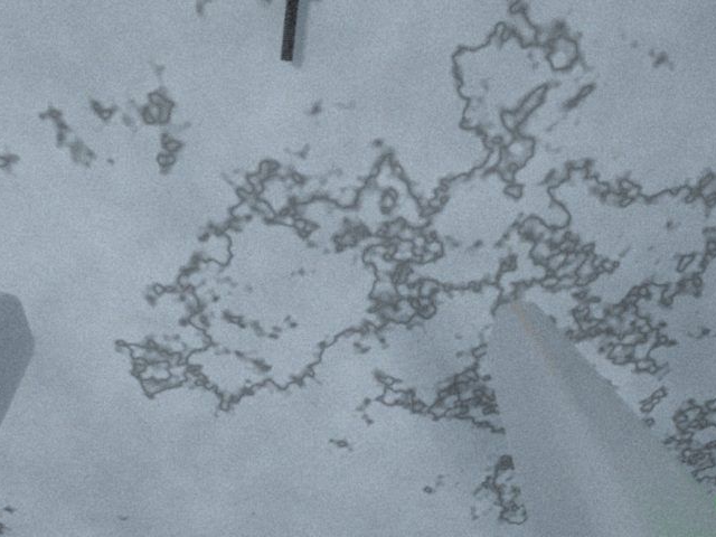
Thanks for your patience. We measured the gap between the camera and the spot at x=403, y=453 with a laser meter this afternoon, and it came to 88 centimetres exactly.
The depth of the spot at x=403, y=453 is 88 centimetres.
